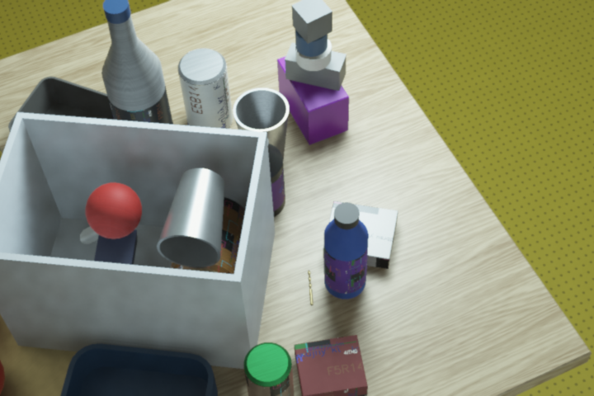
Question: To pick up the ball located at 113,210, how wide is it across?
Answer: Edge to edge, the ball located at 113,210 spans 6.4 centimeters.

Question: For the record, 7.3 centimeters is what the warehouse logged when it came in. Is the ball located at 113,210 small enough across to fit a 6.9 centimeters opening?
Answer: no

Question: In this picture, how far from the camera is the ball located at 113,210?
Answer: In camera coordinates, the ball located at 113,210 has a depth of 135.1 centimeters.

